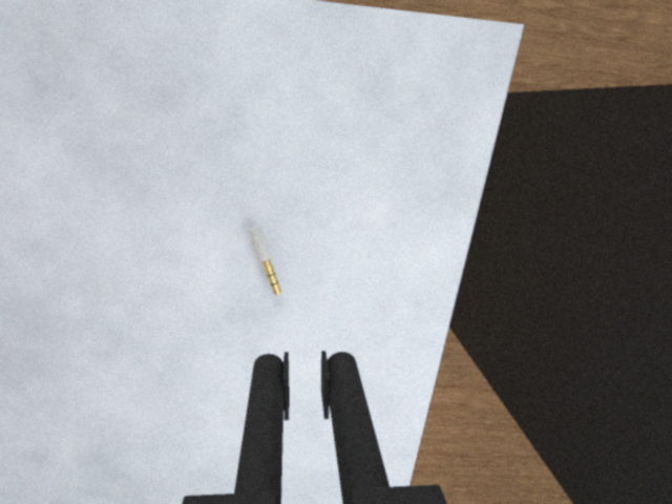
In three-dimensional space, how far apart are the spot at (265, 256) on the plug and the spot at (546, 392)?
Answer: 68.4 cm
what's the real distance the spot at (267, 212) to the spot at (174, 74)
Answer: 10.4 cm
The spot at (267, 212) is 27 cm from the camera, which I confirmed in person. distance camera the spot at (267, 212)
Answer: 27 cm
